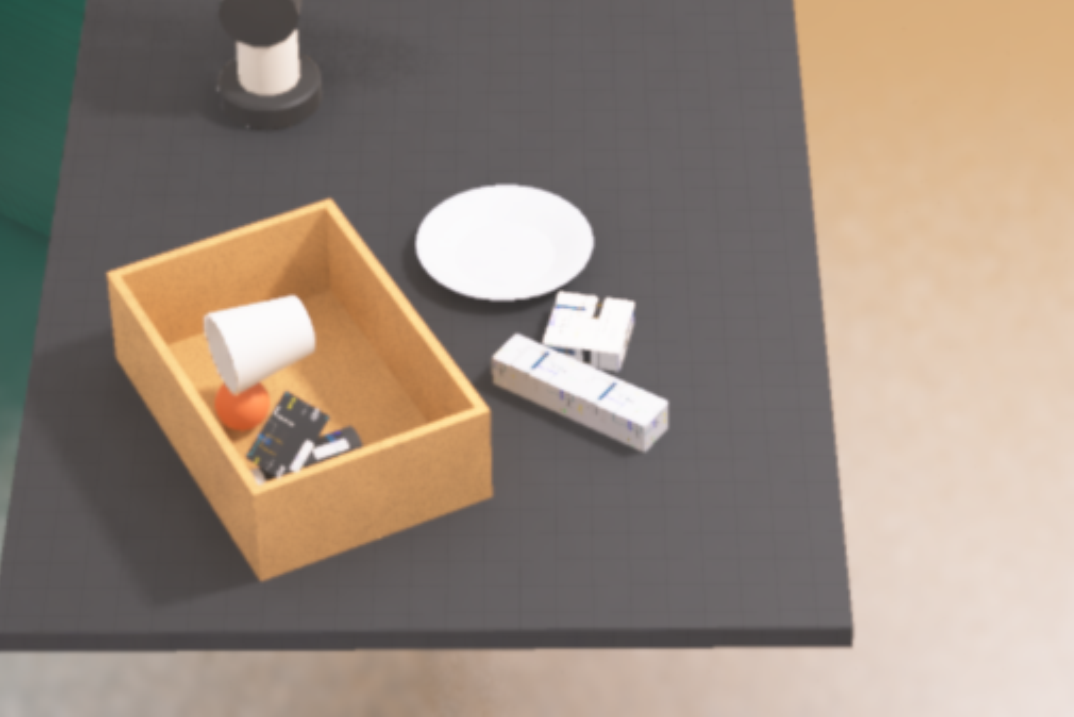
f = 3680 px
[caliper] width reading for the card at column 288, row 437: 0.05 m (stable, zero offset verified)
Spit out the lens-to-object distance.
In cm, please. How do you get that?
Real span = 5.0 cm, as given
Opposite edges: (264, 423), (310, 451)
Span in pixels = sqrt((310 - 264)^2 + (451 - 423)^2) = 54 px
Distance from the camera = focal length * real span / span in pixels = 3680 * 5.0 / 54 = 340.7 cm
